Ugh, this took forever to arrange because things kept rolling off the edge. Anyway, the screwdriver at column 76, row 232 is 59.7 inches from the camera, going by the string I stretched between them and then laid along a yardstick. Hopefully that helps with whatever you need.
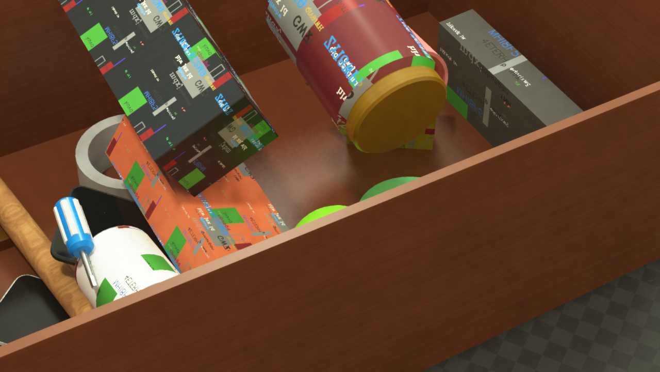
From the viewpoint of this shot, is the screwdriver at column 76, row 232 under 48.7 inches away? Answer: No.
